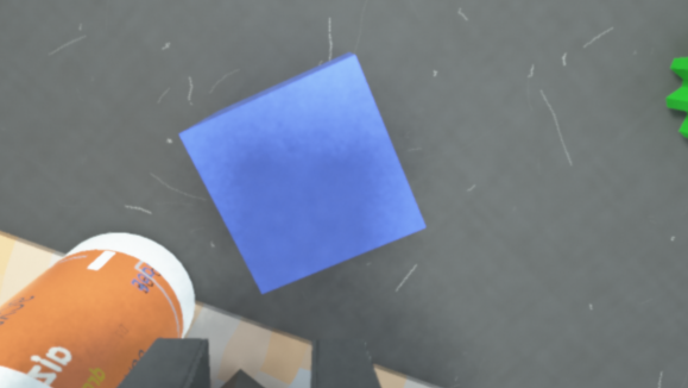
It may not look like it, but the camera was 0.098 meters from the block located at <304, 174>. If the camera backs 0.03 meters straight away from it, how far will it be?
It works out to 0.128 meters.
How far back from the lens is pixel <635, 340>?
The camera sees pixel <635, 340> at a depth of 0.148 meters.
